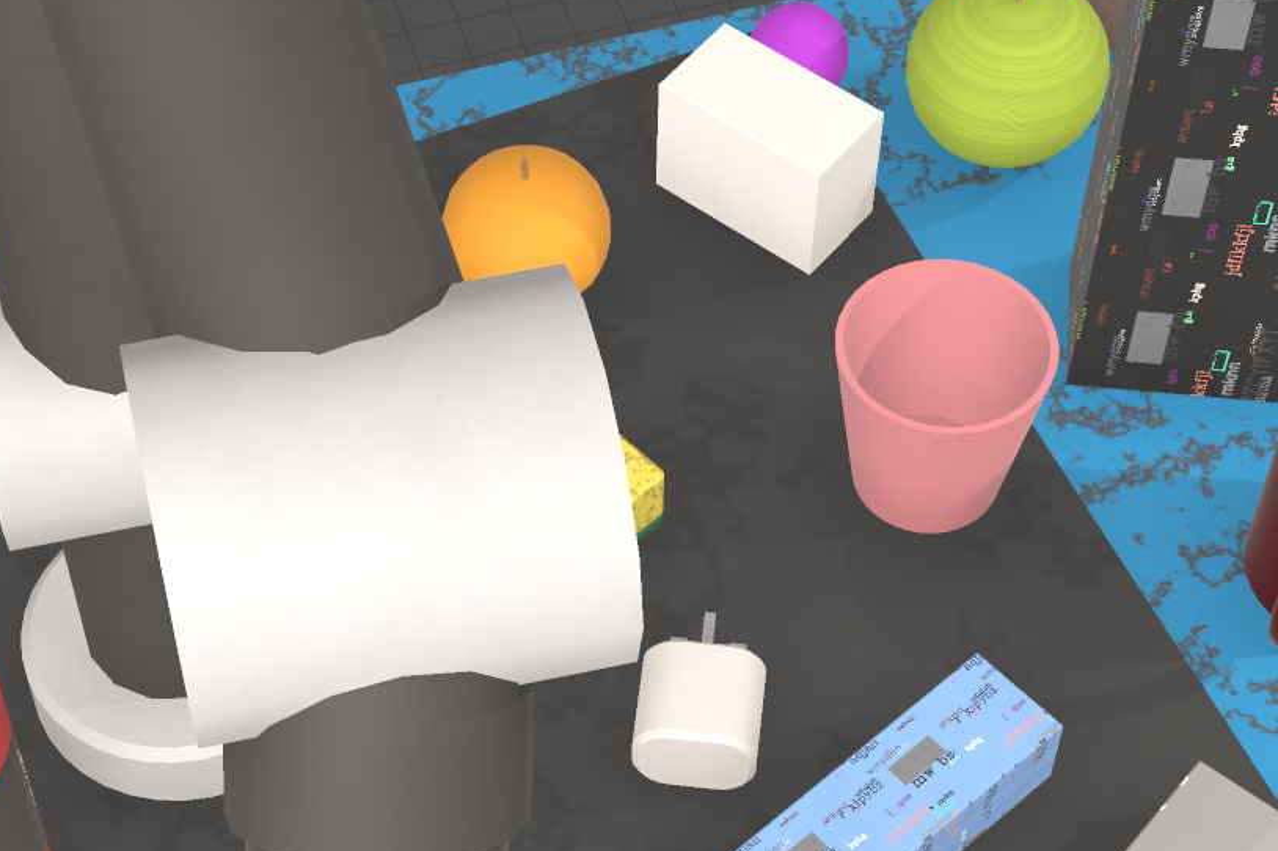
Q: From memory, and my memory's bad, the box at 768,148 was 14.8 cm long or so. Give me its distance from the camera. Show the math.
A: Actual size ~ 10.3 cm
Opposite edges: (660, 84), (872, 209)
Size in the image = sqrt((872 - 660)**2 + (209 - 84)**2) = 246 px
Focal length ~ 2970 px
Depth = focal length * actual size / size in the image = 2970 * 10.3 / 246 = 124.4 cm
